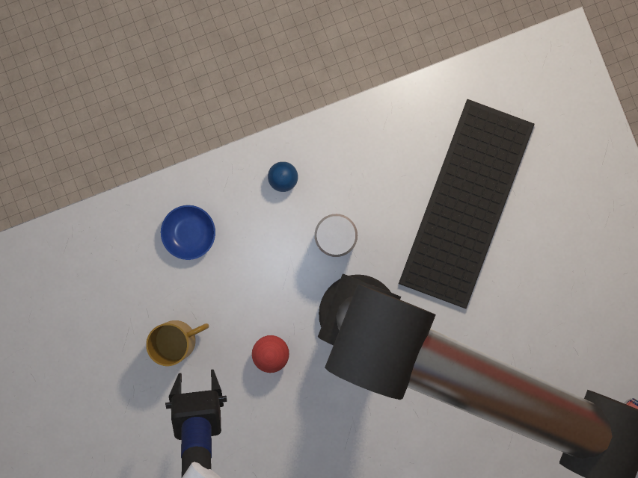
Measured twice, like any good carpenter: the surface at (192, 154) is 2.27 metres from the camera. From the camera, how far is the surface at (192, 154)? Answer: 2.27 metres
